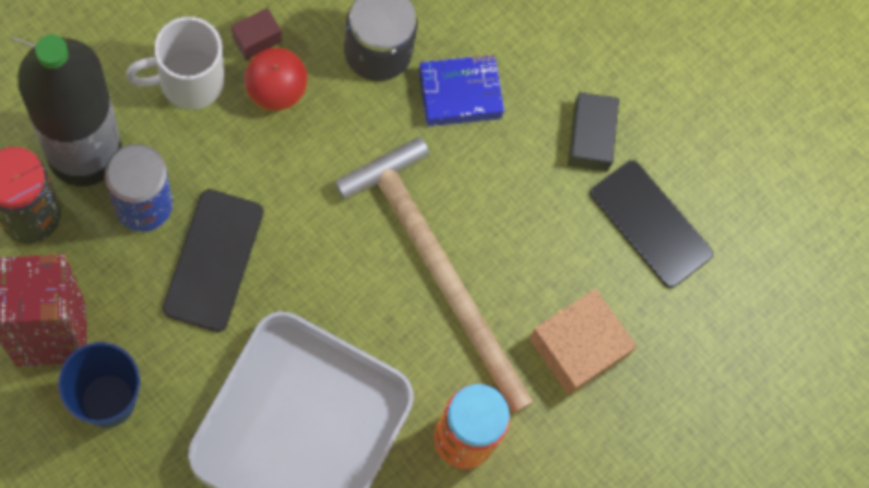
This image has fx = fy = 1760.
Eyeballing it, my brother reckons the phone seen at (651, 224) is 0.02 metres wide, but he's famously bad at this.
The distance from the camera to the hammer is 1.94 metres.
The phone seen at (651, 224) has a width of 0.07 metres.
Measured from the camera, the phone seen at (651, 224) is 1.98 metres away.
